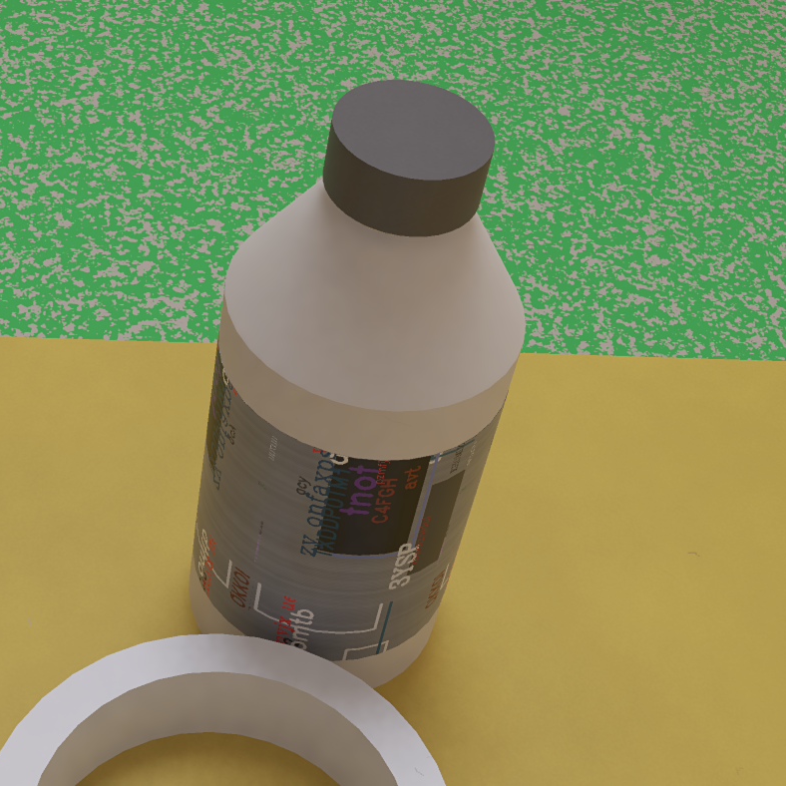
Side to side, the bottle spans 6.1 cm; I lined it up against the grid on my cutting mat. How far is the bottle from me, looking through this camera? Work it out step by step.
Physical span = 6.1 cm (from the question)
Endpoints: (219, 328), (500, 417)
Span in pixels = √((500 − 219)² + (417 − 328)²) = 295 px
Focal length ≈ 1540 px
Depth = focal length × physical span / span in pixels = 1540 × 6.1 / 295 = 31.8 cm
